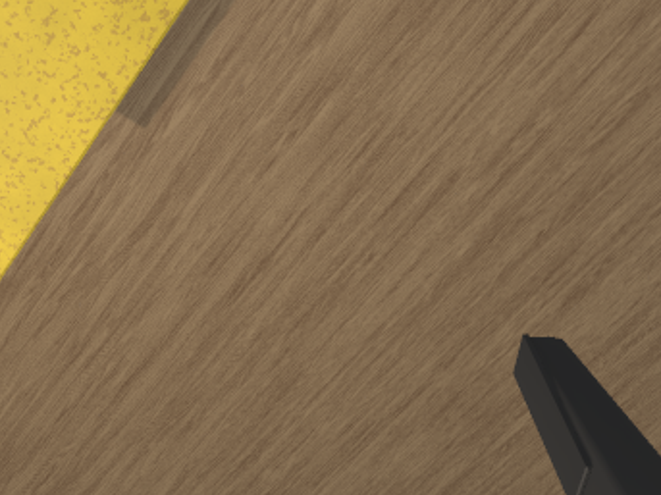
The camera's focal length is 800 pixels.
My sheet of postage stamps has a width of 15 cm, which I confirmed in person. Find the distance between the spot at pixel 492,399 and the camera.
172.5 cm

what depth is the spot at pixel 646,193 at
152.1 cm

